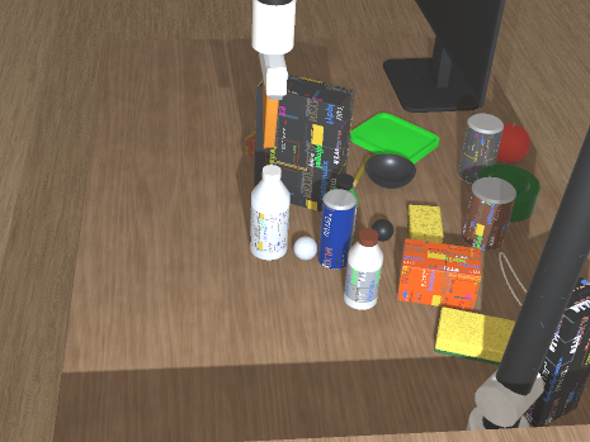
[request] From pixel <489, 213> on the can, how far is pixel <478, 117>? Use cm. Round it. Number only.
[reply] 24
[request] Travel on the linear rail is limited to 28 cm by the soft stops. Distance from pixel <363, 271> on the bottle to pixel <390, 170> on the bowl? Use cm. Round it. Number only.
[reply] 39
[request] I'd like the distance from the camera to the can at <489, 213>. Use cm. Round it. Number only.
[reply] 151
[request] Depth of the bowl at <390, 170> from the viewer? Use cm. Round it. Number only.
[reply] 173
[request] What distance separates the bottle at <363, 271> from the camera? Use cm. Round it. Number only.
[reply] 139
